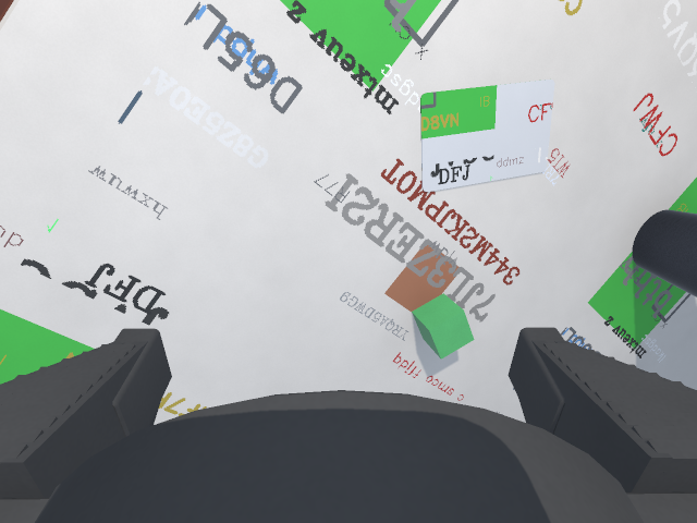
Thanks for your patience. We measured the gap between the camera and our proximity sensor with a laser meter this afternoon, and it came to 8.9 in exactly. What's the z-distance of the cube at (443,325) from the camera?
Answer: Around 10.1 in
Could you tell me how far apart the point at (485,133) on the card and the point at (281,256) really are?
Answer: Around 5.4 in
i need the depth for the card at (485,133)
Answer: Around 9.7 in
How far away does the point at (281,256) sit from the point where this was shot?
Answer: Around 9.3 in
